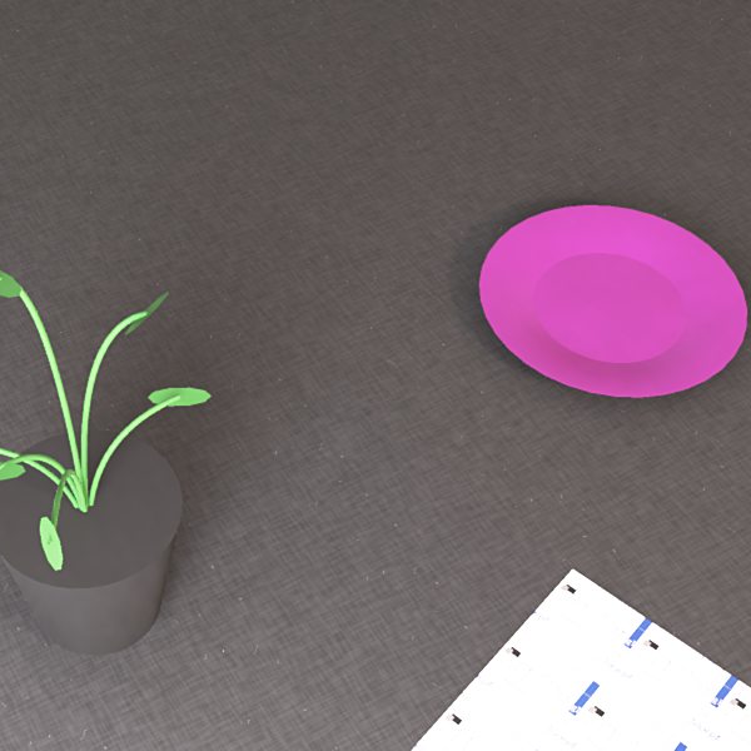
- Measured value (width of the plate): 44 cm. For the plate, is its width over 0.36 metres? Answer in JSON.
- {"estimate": true}
